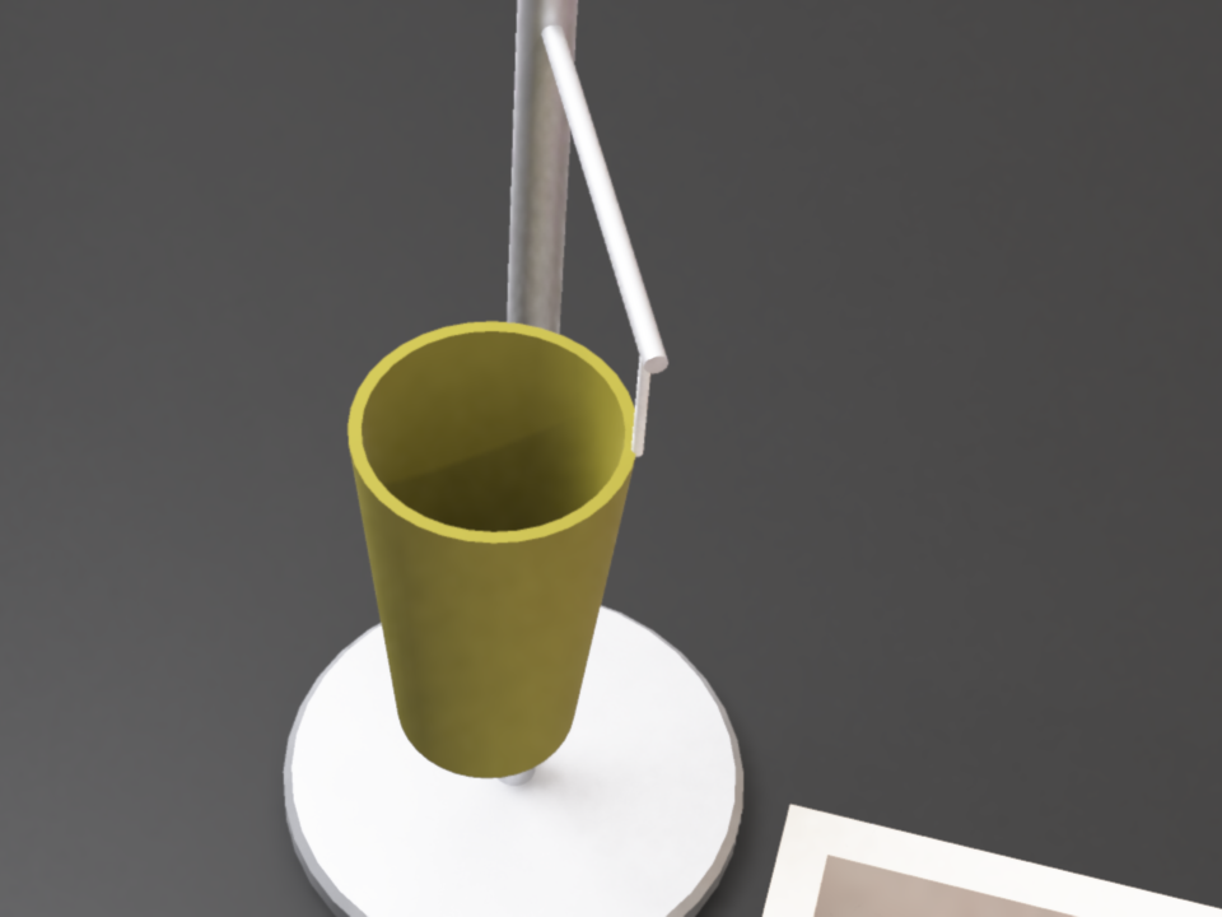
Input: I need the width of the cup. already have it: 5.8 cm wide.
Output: That's given as 5.8 cm.
